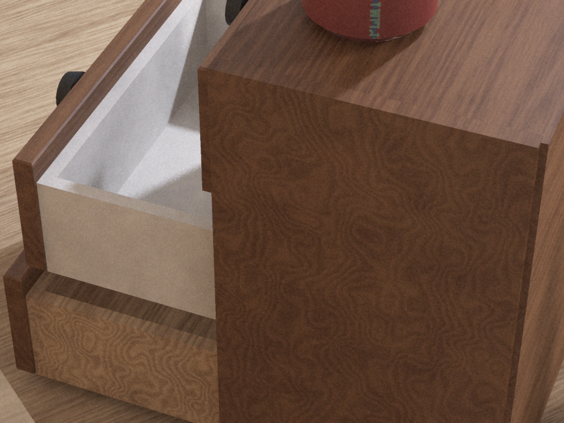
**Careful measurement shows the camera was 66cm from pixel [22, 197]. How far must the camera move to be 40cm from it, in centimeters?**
26cm.

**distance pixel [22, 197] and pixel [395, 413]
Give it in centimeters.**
~17.1cm.

